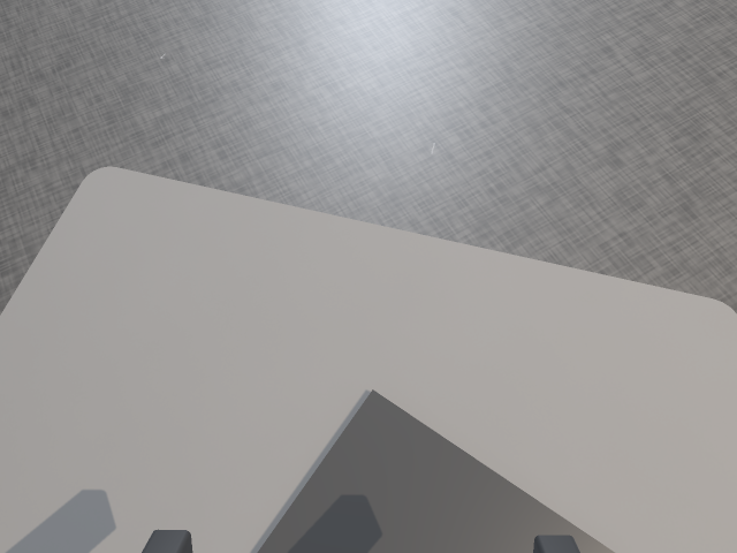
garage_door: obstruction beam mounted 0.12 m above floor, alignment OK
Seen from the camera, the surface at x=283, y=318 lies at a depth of 0.209 m.
